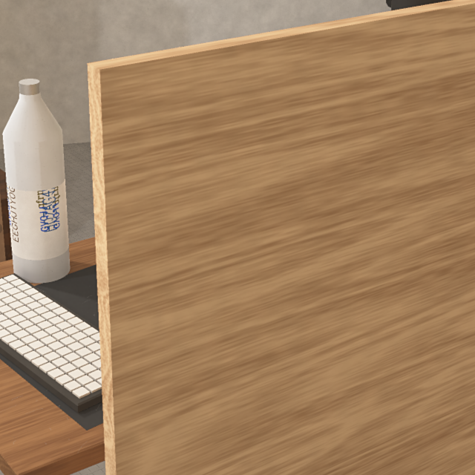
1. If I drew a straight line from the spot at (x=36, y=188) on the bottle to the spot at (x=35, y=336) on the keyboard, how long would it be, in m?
Approximately 0.24 meters.
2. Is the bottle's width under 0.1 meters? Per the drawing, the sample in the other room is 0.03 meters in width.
Yes.
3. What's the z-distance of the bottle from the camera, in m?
Approximately 1.58 meters.
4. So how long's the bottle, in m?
Approximately 0.32 meters.
